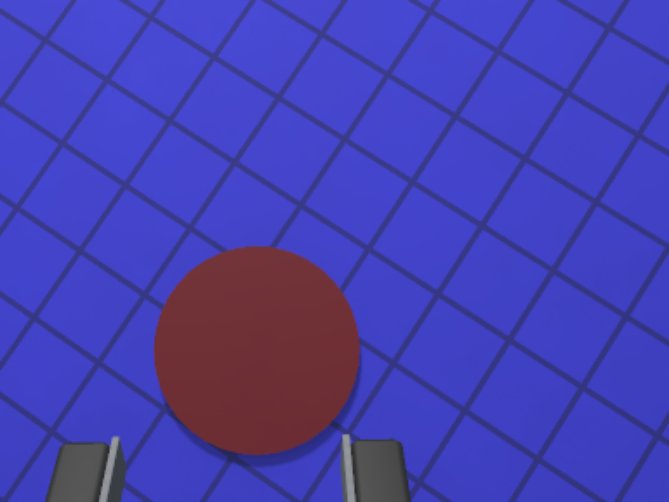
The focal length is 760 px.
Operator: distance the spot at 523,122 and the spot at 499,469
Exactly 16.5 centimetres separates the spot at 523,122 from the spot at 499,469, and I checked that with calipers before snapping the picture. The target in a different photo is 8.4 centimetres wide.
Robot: 16.5 centimetres
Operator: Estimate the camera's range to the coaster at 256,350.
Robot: about 35.8 centimetres
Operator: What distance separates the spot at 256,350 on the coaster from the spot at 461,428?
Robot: about 10.2 centimetres
